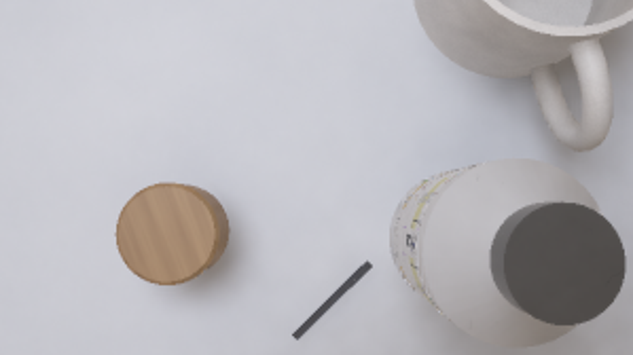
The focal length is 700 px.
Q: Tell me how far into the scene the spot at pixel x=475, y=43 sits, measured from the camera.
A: About 26.1 cm from the camera.
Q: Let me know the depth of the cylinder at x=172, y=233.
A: Around 25.9 cm.
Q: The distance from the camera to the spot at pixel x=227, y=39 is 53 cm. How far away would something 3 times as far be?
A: That comes to 159 cm.
